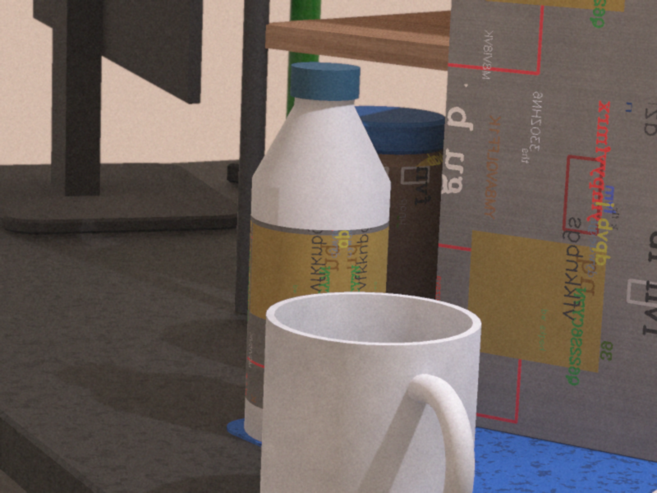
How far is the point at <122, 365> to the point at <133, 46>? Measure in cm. 34.3 centimetres
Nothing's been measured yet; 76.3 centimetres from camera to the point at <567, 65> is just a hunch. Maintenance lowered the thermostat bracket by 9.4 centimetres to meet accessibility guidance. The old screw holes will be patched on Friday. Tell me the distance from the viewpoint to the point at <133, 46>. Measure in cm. 122.3 centimetres
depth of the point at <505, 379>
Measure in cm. 84.3 centimetres
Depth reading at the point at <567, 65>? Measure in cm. 80.4 centimetres
